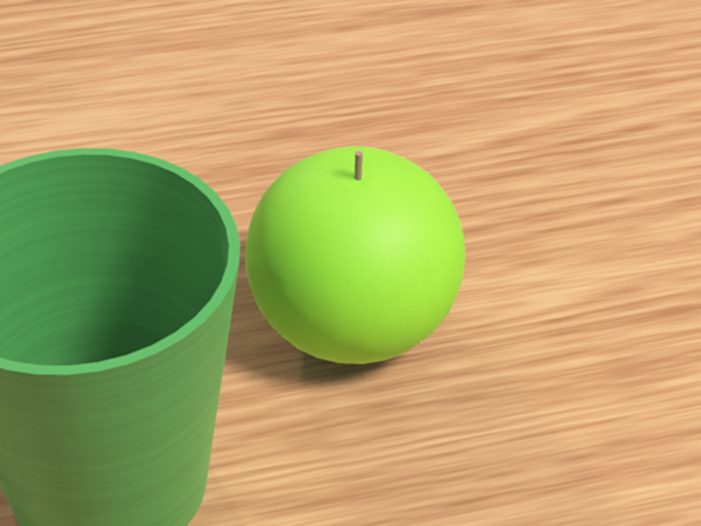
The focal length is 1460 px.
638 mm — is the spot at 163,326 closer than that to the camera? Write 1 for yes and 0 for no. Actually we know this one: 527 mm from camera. 1
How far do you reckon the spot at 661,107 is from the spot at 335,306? 252 mm.
